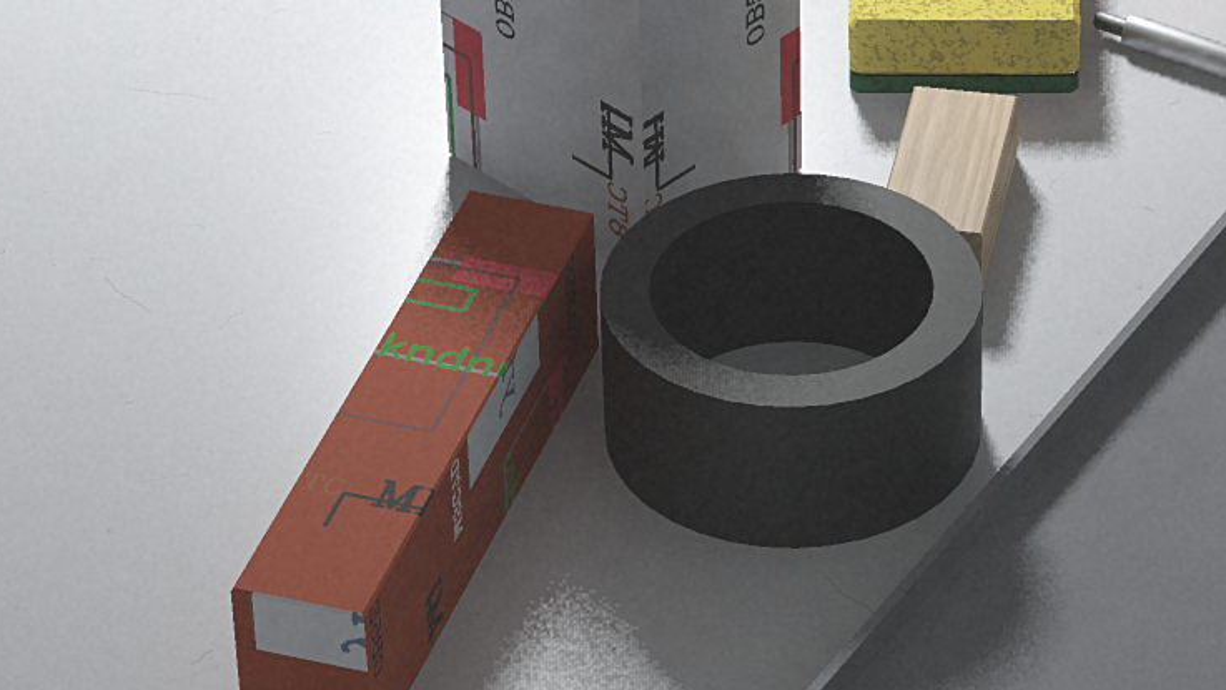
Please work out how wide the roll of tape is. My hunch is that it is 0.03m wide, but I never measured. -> I'd say 0.1m.
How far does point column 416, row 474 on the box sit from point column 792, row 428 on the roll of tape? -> Around 0.1m.
